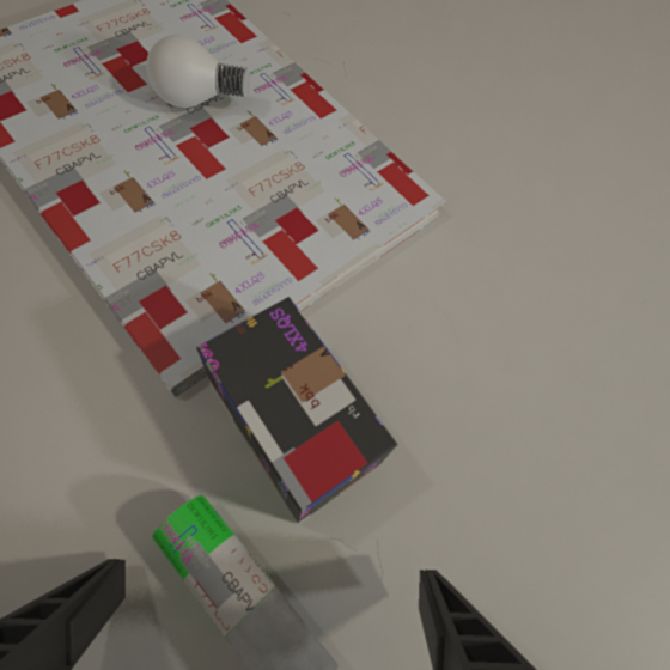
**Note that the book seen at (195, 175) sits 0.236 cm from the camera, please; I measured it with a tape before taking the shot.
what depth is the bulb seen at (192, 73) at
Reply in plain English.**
Close to 0.231 metres.

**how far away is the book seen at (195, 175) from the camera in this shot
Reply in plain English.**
That 0.236 cm doesn't fit this picture. I'd estimate 0.236 metres.

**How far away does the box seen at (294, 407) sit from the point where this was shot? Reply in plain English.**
That's 0.164 metres.

